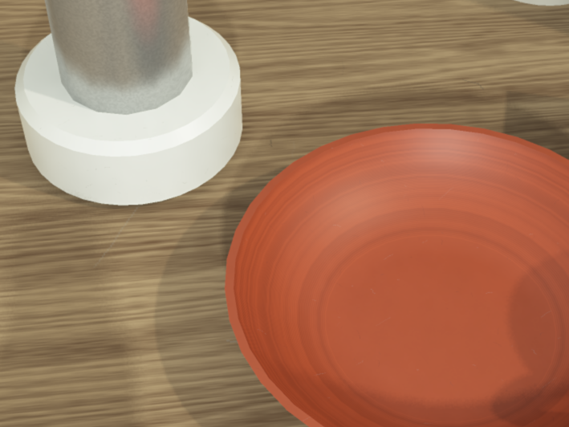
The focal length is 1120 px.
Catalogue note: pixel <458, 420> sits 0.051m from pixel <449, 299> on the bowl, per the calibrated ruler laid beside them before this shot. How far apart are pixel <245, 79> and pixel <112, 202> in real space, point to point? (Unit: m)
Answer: Approx. 0.093m
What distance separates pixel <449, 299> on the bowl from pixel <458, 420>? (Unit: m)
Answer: 0.051m
